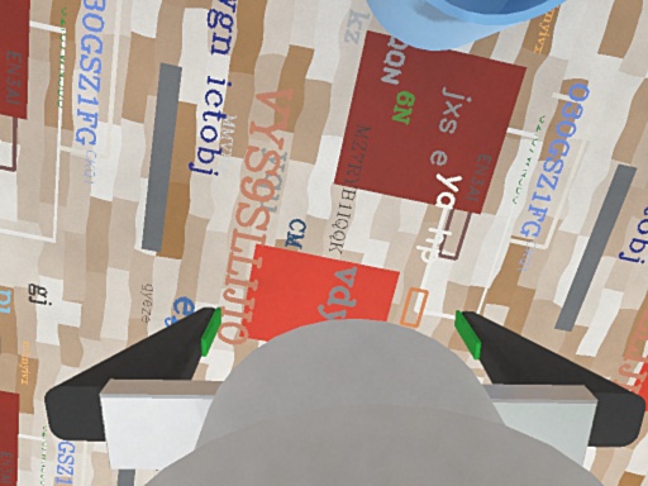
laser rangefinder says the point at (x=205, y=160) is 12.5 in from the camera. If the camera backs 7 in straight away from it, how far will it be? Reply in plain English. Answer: That would be 19.5 in.
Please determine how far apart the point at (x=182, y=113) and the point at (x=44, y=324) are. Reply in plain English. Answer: 7.6 in
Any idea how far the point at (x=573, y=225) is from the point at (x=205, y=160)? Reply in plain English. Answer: It comes to 10.4 in.
